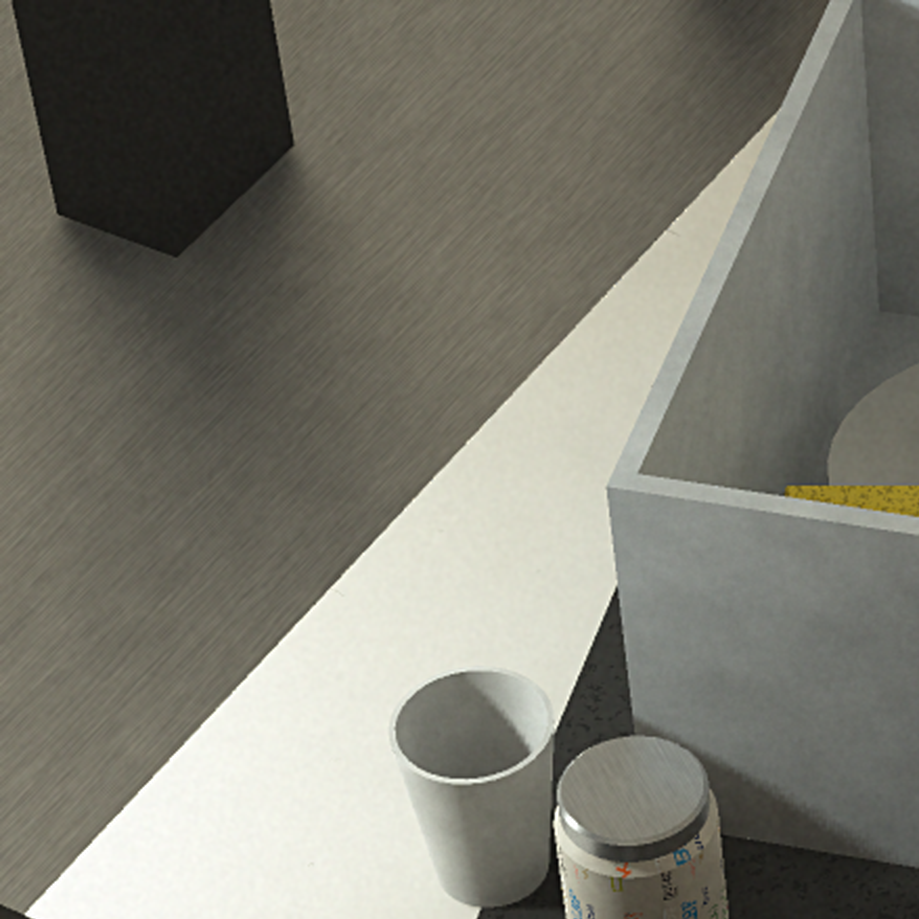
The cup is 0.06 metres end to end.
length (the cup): 0.06 metres.
